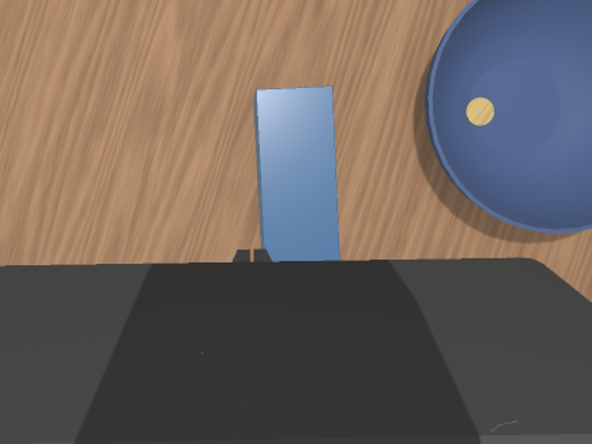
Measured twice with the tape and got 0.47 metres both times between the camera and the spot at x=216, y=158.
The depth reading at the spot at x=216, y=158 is 0.47 metres.
